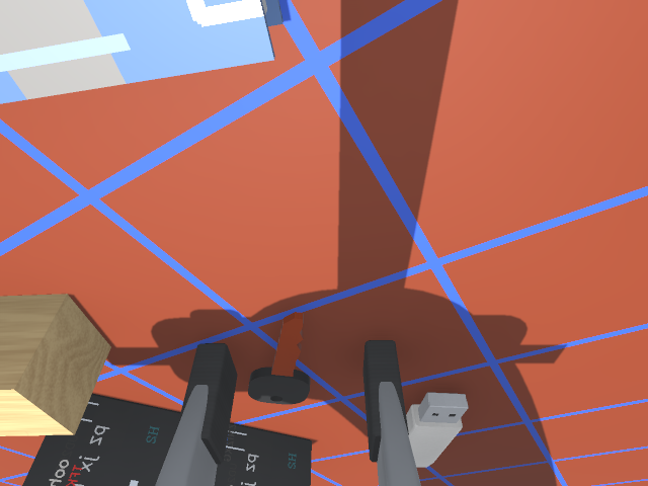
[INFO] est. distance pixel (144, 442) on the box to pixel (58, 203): 90 millimeters
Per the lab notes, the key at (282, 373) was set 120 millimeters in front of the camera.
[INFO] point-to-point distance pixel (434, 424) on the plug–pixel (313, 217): 93 millimeters
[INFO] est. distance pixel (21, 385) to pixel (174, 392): 57 millimeters
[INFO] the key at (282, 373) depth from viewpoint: 120 millimeters
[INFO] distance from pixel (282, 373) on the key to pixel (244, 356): 12 millimeters
